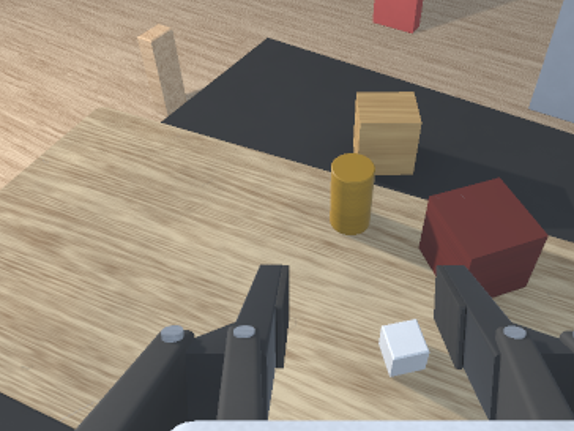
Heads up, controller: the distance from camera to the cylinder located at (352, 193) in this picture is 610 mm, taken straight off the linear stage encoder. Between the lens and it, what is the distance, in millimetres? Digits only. 610
